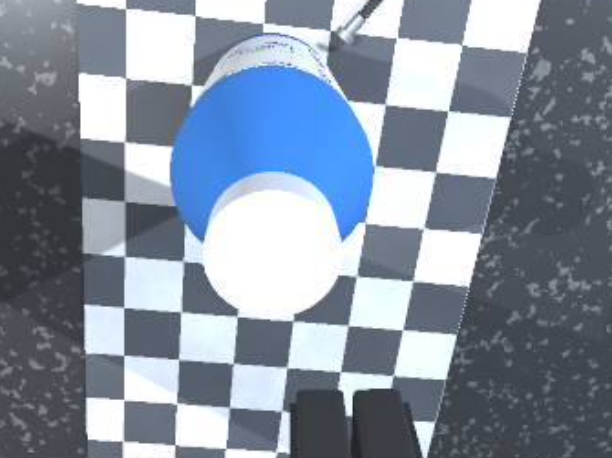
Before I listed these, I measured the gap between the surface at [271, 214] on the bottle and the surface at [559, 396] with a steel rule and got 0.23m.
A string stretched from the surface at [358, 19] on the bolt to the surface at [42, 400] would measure 0.203m.
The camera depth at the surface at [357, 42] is 0.214m.
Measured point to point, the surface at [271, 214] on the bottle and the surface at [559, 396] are 0.23m apart.
